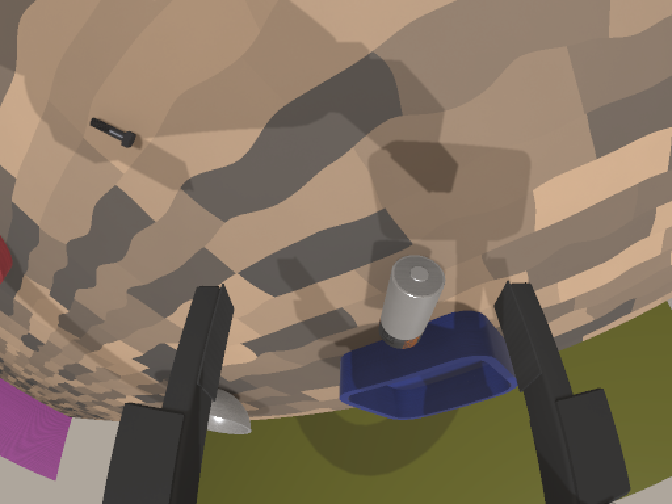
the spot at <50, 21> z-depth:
0.07 metres
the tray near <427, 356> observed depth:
0.19 metres
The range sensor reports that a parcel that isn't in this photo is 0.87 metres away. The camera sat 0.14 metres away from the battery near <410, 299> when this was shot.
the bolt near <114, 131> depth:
0.1 metres
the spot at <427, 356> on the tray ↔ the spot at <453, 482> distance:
0.47 metres
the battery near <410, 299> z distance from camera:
0.14 metres
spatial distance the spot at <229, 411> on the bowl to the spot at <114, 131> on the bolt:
0.27 metres
